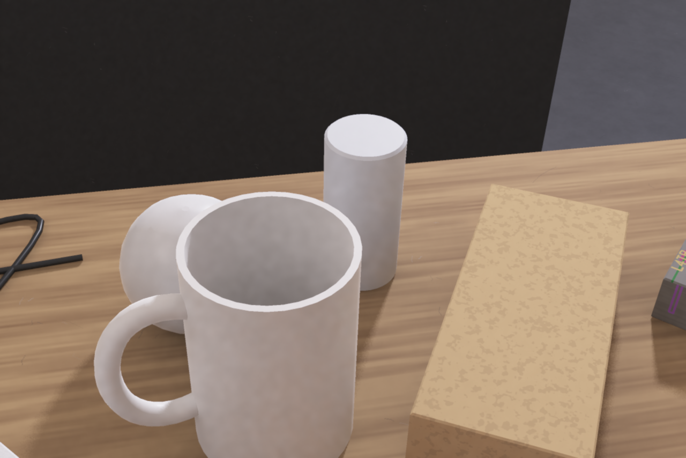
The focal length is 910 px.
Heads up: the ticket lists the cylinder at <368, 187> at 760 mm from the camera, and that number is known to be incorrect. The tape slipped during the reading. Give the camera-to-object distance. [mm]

431 mm.

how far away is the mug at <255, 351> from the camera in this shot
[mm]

331 mm.

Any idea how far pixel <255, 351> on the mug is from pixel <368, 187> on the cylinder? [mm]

127 mm.

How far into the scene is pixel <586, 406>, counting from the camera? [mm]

372 mm.

